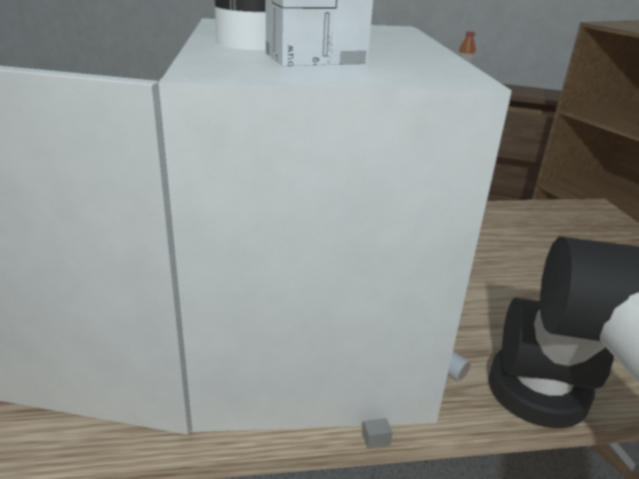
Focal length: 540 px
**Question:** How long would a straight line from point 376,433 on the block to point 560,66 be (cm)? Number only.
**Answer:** 267.1

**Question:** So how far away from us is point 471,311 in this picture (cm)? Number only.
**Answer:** 94

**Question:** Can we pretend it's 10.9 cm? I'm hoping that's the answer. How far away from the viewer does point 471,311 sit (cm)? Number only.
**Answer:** 94

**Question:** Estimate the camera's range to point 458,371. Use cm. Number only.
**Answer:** 77.4

